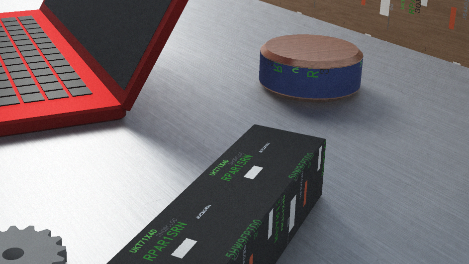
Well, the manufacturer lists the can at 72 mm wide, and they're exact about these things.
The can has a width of 72 mm.
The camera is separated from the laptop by 583 mm.
